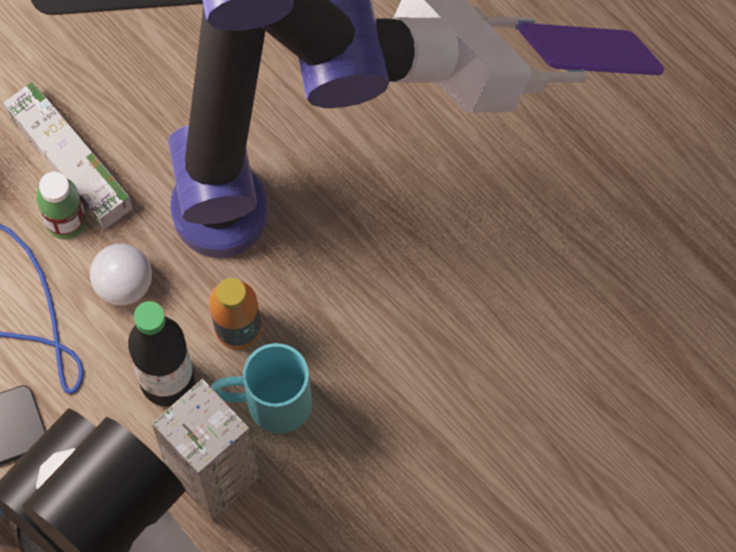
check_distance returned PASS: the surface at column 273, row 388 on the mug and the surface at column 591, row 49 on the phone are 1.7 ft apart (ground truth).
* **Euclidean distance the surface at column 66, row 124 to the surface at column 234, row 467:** 1.5 ft
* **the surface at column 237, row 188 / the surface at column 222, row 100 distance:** 0.8 ft
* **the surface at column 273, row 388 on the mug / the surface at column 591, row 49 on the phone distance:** 1.7 ft
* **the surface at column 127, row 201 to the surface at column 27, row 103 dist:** 0.5 ft
